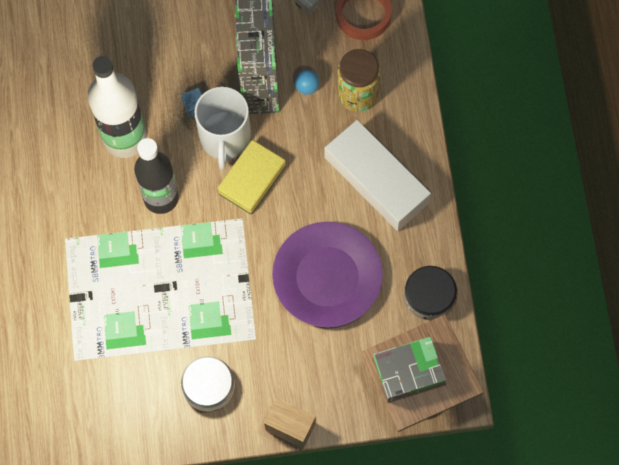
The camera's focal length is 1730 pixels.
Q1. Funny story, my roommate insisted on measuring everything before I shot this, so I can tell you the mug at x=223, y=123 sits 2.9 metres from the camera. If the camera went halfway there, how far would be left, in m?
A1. 1.45 metres

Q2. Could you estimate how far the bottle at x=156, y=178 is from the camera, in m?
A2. about 2.71 metres

